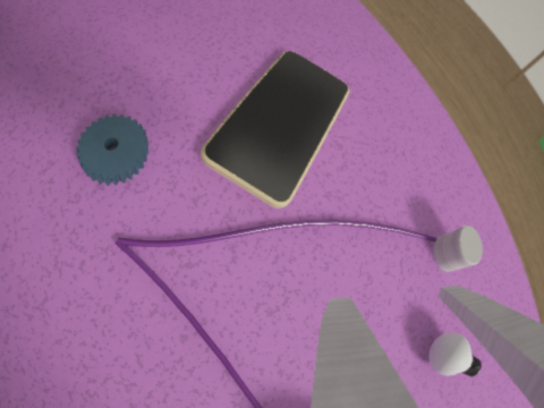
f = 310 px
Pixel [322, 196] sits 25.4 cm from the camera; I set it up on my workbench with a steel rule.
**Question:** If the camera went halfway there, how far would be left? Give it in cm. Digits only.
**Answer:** 12.7

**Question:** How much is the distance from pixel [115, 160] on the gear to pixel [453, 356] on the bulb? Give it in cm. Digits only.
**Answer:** 30

